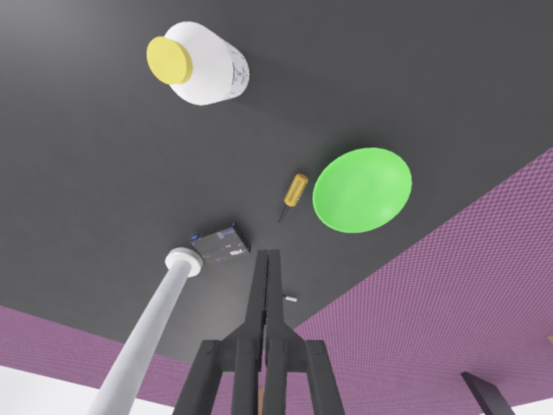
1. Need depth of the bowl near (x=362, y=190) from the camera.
about 0.408 meters
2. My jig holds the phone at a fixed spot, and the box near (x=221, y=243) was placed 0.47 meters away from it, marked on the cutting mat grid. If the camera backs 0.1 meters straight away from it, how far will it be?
0.57 meters
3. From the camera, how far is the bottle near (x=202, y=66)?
about 0.181 meters
